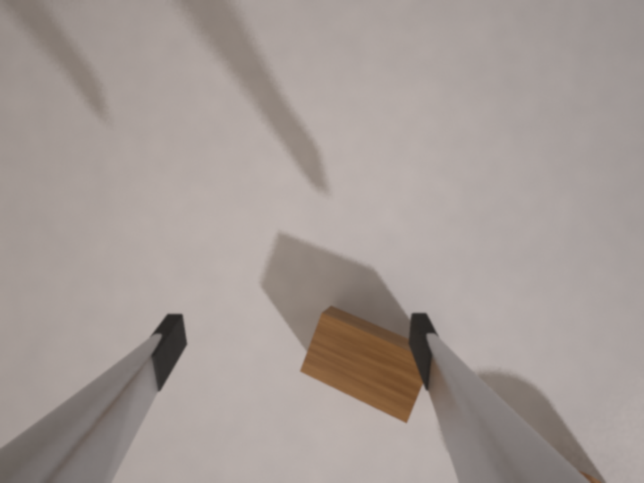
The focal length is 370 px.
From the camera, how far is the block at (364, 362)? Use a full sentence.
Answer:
In camera coordinates, the block at (364, 362) has a depth of 16.5 centimetres.
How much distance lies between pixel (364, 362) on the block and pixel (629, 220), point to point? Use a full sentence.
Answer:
The direct distance between pixel (364, 362) on the block and pixel (629, 220) works out to 13 centimetres.
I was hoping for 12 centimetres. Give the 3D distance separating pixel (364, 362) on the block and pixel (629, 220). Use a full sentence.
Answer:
Measured in 3D, the distance from pixel (364, 362) on the block to pixel (629, 220) is 13 centimetres.
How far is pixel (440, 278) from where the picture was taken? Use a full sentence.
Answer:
The distance between the lens and pixel (440, 278) is 17.6 centimetres.
